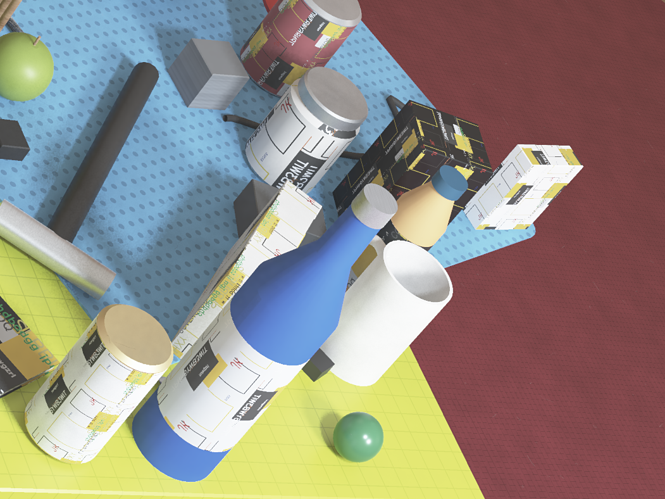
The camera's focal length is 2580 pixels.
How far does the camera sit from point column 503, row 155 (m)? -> 4.04
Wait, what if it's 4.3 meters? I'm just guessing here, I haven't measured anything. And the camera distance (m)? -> 4.04
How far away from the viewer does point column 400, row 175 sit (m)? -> 2.34
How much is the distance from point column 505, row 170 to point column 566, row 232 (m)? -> 1.51
